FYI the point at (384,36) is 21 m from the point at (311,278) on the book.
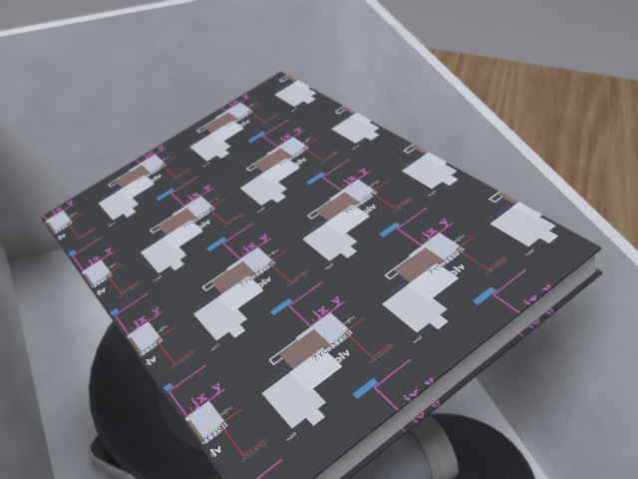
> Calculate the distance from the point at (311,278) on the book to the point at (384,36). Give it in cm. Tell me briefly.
21 m can't be right. It looks like about 21cm.
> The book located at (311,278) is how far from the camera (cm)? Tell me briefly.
Roughly 31cm from the viewpoint.
